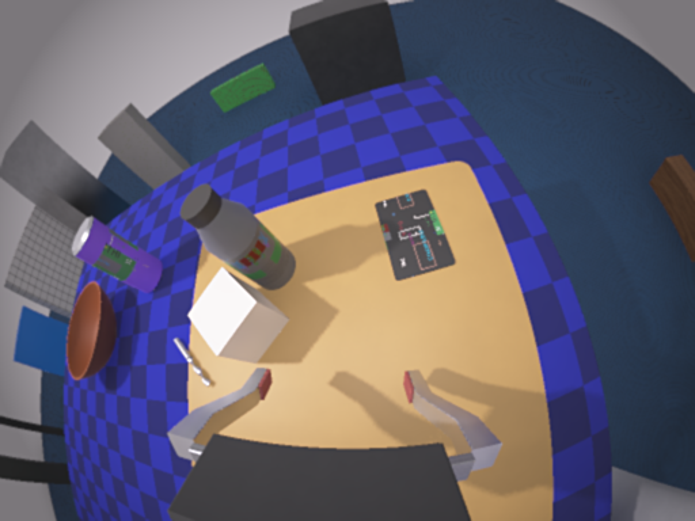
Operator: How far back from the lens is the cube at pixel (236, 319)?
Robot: 19 centimeters
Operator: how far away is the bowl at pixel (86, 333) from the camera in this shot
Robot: 31 centimeters
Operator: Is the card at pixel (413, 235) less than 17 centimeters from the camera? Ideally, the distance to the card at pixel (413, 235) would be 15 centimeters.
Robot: No
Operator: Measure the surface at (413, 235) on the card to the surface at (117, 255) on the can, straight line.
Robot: 34 centimeters
